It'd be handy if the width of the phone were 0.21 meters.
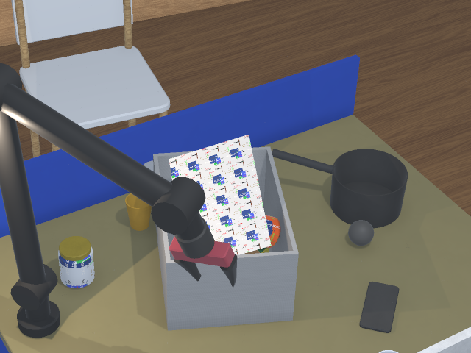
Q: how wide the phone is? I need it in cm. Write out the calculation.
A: Depth ≈ 251.0 cm
Endpoints: (364, 304), (394, 310)
Span in the image = √((394 − 364)² + (310 − 304)²) = 31 px
Focal length ≈ 1030 px
Physical span = depth × span in the image ÷ focal length = 251.0 × 31 ÷ 1030 = 7.6 cm
